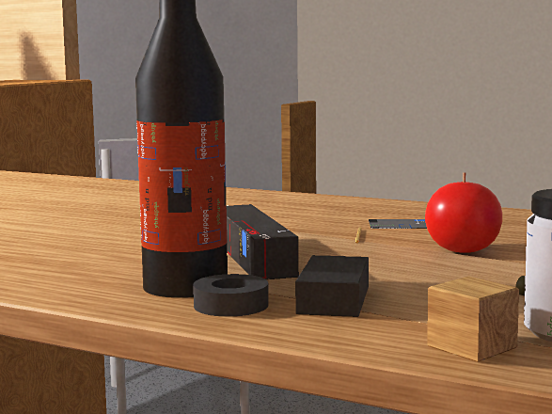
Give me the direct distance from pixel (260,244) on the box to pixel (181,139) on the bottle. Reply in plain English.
roughly 13.2 cm
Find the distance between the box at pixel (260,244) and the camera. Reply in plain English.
Around 82.1 cm.
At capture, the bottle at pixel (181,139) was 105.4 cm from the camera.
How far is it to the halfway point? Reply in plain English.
Going by the figure you gave, it's 52.7 cm.
